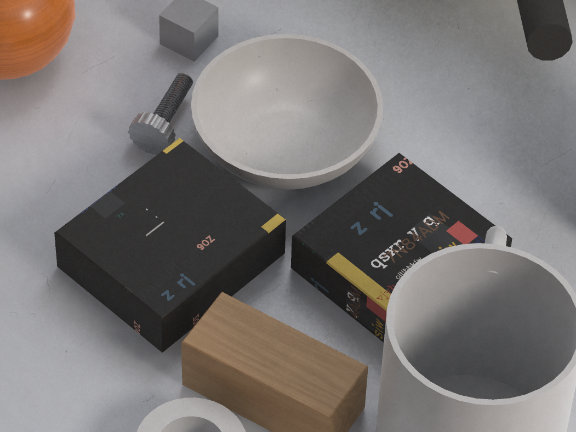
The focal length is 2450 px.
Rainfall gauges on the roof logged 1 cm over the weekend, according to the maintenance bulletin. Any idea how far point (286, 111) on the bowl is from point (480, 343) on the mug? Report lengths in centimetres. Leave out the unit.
19.6
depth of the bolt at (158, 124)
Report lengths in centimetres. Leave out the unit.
127.2
